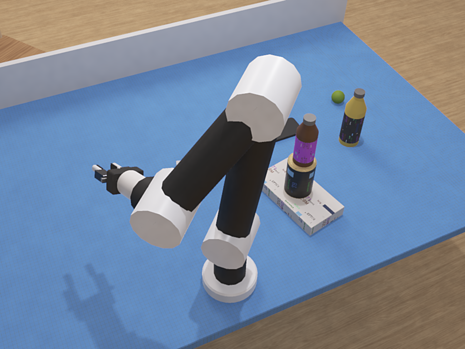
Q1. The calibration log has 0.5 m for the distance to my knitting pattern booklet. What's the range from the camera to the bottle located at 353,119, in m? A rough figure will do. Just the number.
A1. 1.6

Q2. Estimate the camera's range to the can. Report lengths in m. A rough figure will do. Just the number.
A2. 1.4

